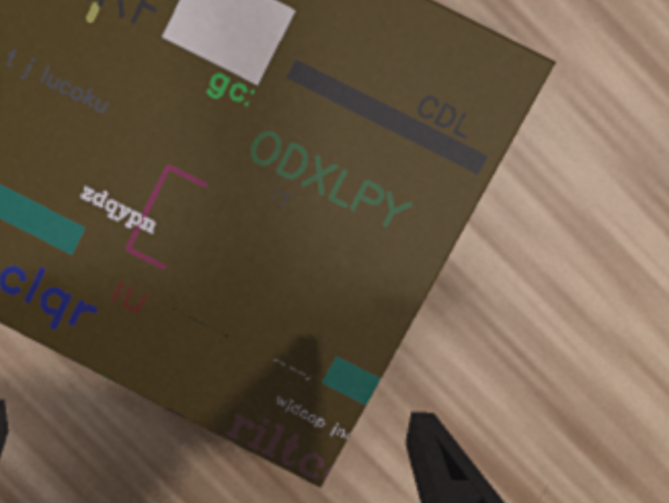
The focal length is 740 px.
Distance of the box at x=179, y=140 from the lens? 6.8 inches
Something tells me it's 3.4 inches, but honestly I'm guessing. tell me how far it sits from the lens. 6.8 inches
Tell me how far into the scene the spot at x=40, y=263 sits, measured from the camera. 6.9 inches
